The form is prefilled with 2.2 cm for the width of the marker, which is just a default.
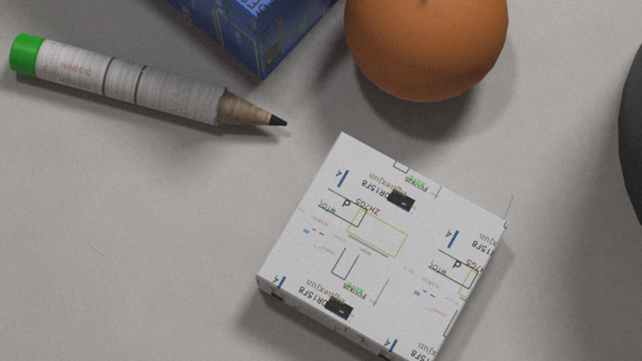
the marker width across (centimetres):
1.8
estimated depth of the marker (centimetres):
63.7
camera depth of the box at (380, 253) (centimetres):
60.4
